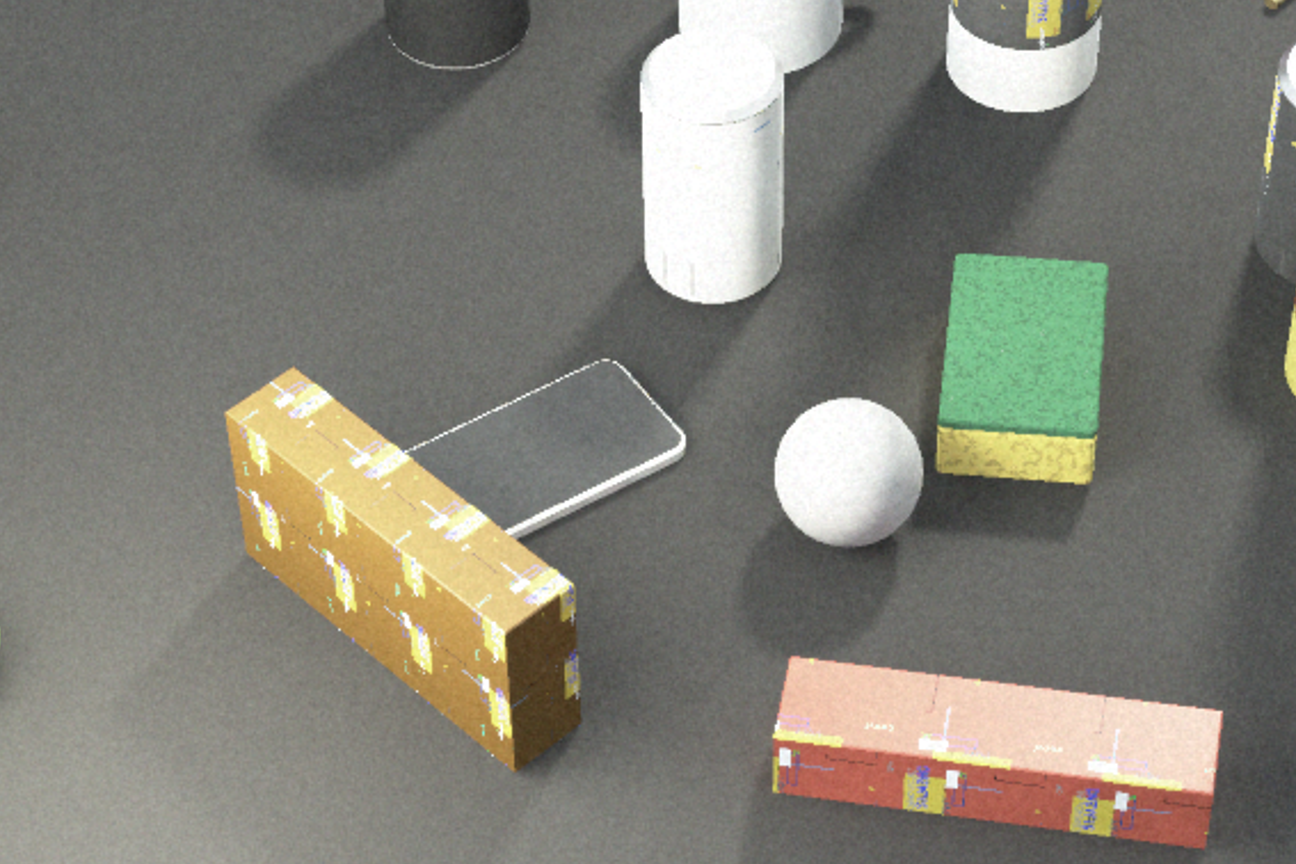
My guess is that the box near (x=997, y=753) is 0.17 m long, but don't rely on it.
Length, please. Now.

Probably 0.18 m.

